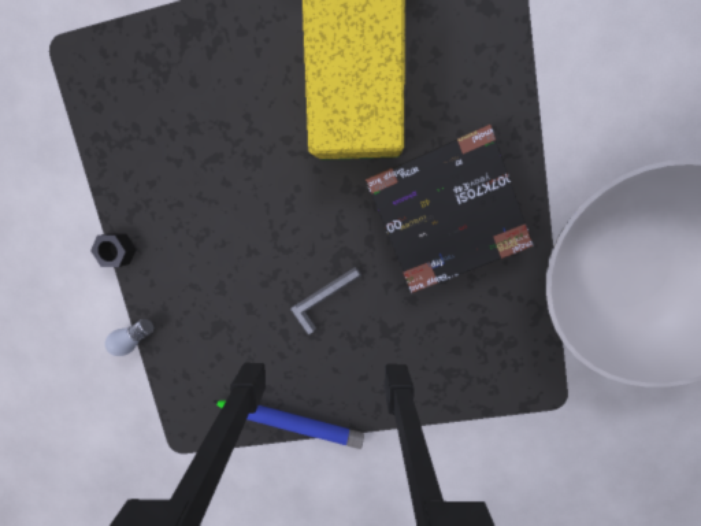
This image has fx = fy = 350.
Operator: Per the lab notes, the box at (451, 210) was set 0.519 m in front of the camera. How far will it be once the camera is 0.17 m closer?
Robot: 0.349 m.
